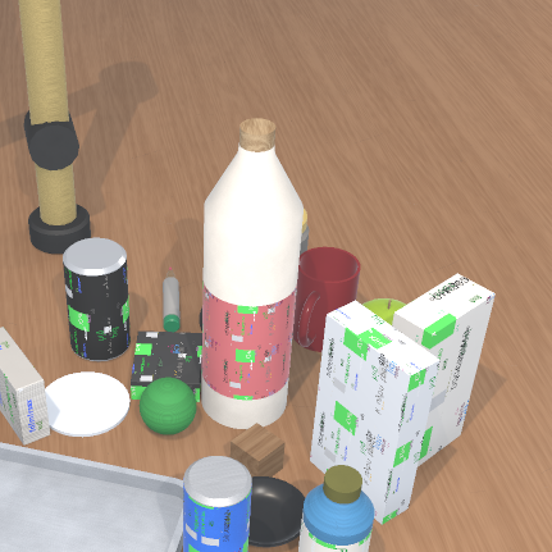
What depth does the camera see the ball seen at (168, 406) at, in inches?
37.6
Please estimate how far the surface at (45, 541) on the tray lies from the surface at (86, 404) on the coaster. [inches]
7
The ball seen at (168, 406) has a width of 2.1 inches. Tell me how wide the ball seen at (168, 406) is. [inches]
2.1
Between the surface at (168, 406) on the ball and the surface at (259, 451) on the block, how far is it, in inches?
3.9
